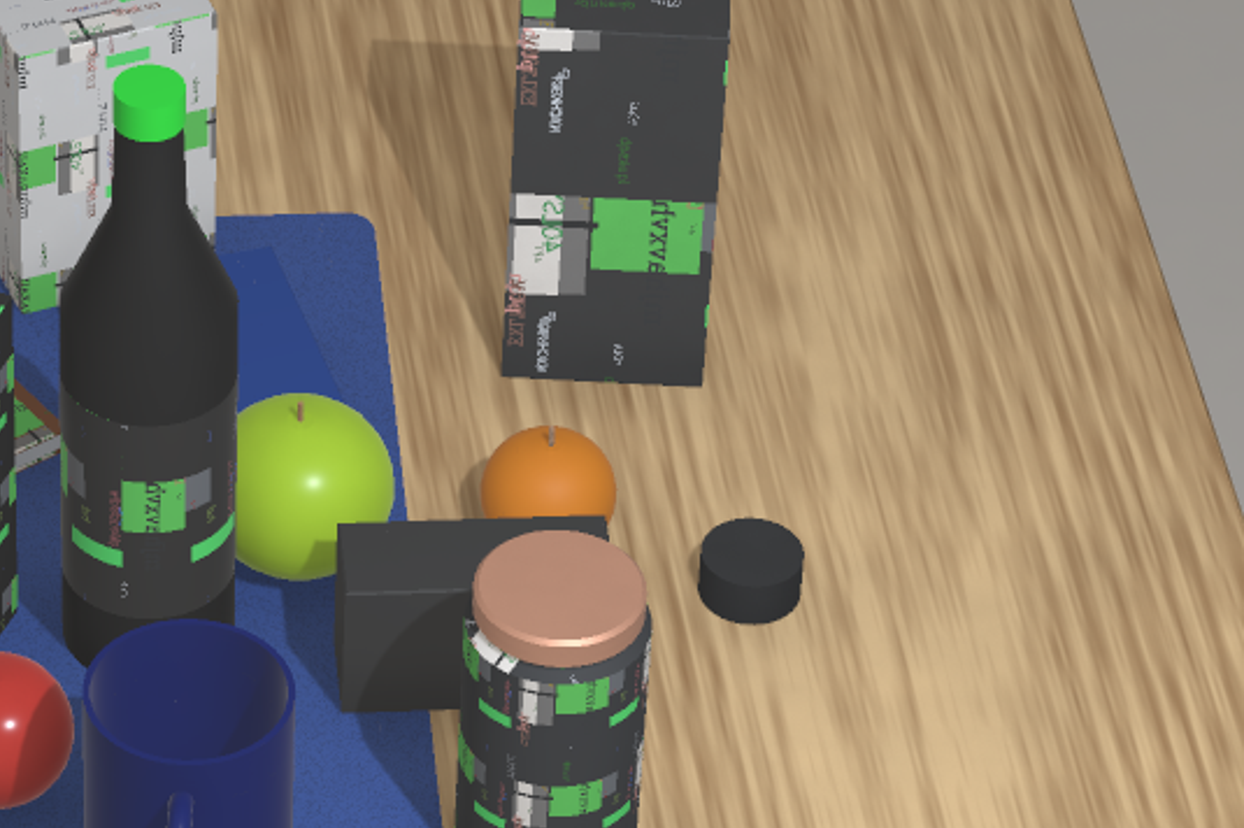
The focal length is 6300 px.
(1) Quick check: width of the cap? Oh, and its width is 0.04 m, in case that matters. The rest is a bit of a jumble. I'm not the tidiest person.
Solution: 0.04 m.
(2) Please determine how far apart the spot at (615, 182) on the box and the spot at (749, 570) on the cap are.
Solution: ~0.17 m.
